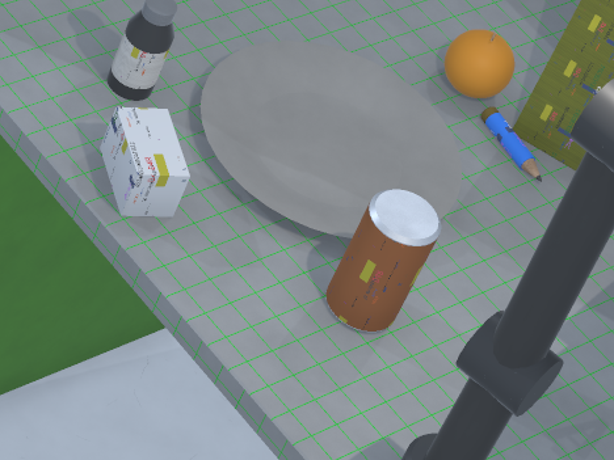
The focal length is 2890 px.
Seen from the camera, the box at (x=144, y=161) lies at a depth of 252 centimeters.
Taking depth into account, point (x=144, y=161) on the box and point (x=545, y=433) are 42 centimeters apart.
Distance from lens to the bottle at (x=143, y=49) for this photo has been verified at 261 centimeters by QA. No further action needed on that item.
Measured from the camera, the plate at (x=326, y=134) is 270 centimeters away.
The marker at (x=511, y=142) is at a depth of 277 centimeters.
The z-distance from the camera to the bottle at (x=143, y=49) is 261 centimeters.
